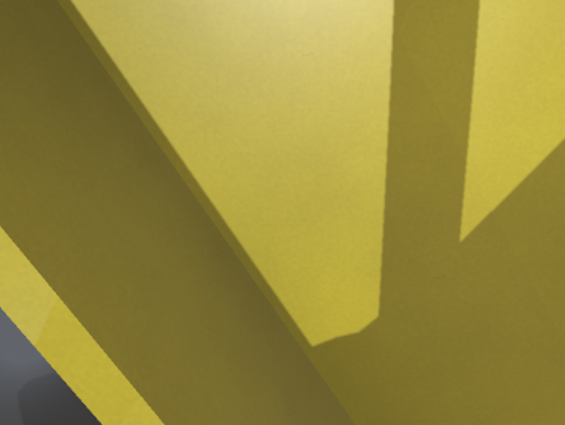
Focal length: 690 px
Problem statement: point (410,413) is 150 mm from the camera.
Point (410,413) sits 150 mm from the camera.
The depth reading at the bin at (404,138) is 123 mm.
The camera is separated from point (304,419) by 131 mm.
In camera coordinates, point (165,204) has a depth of 121 mm.
